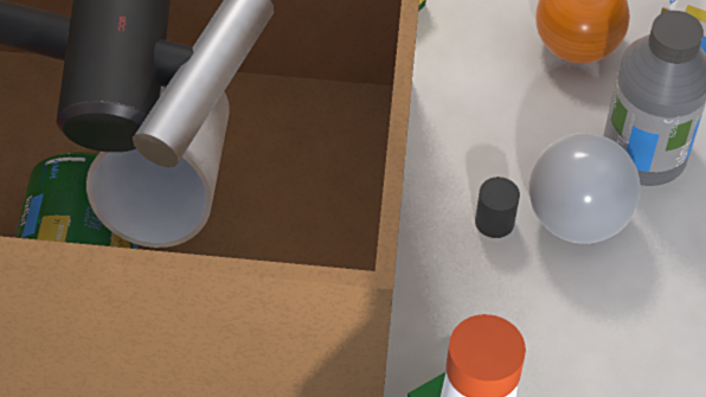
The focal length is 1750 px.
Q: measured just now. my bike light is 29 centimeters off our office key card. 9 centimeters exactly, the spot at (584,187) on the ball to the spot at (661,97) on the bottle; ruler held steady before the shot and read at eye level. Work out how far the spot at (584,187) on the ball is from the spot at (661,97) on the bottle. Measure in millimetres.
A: The stated value is 90 mm.
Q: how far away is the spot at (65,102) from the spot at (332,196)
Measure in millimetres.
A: It comes to 289 mm.
